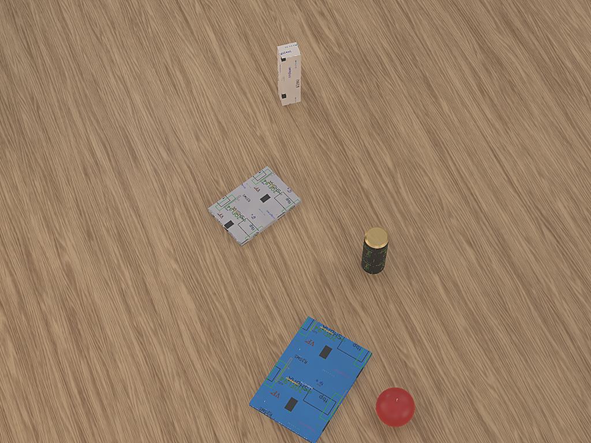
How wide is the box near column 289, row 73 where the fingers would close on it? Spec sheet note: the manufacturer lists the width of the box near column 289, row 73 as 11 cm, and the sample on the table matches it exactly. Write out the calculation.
Real size ≈ 11.0 cm (from the question)
No estimate is needed, so the answer is 11.0 cm.
